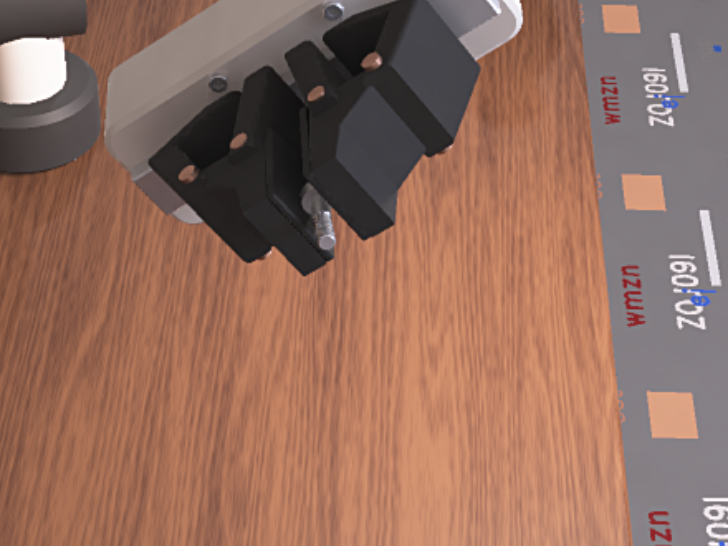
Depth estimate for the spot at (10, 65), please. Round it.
1.02 metres.
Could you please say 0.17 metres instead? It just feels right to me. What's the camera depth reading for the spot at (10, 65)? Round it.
1.02 metres.
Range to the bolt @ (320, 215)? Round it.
0.46 metres.
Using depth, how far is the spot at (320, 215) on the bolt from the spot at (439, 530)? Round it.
0.42 metres.
